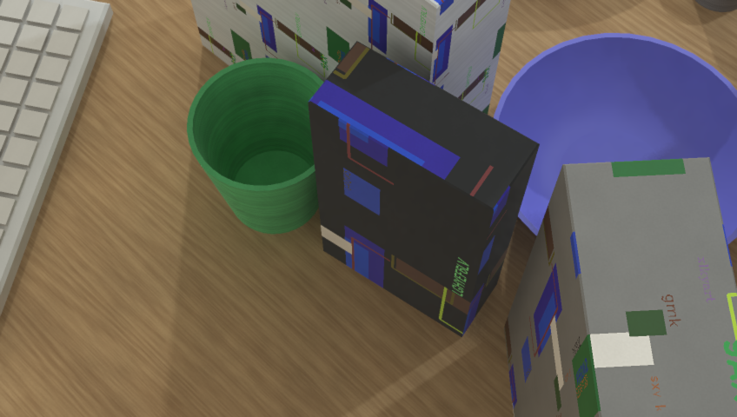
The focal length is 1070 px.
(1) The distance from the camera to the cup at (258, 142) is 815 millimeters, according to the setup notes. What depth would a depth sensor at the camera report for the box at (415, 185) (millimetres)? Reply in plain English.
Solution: It's 603 millimeters away.
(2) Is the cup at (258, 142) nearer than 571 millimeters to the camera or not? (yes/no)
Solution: No
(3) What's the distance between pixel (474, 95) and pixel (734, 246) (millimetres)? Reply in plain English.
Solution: It comes to 237 millimeters.
